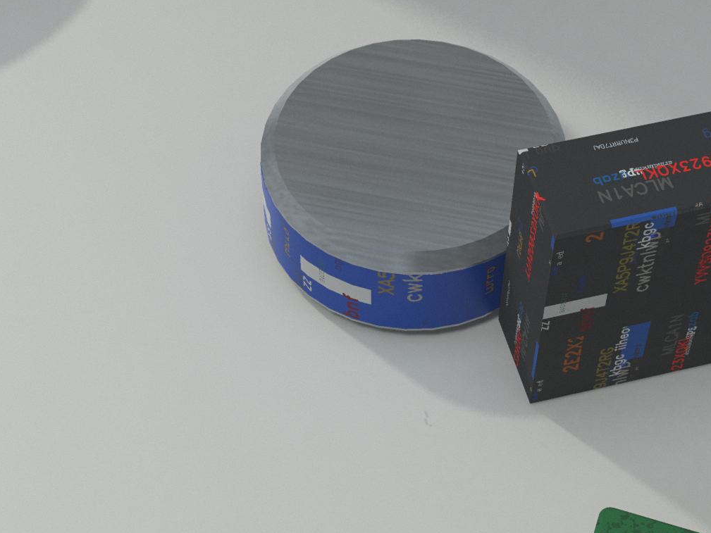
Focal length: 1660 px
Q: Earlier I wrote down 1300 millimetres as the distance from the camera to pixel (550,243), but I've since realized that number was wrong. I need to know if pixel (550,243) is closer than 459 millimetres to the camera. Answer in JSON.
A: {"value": true}
